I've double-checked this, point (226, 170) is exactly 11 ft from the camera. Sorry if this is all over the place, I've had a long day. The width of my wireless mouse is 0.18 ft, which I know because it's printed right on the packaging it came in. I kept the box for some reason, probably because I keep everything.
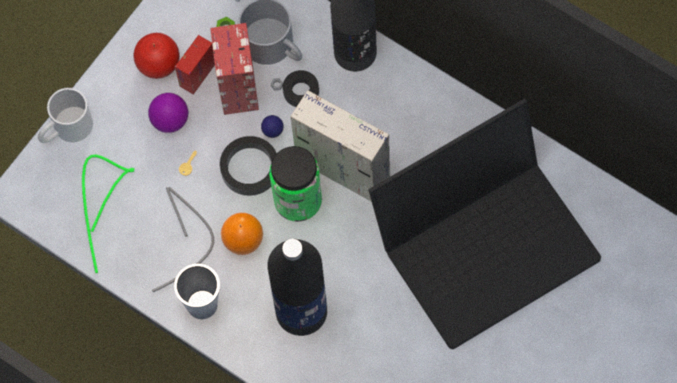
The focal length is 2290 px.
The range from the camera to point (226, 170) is 11 ft.
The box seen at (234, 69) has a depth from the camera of 11 ft.
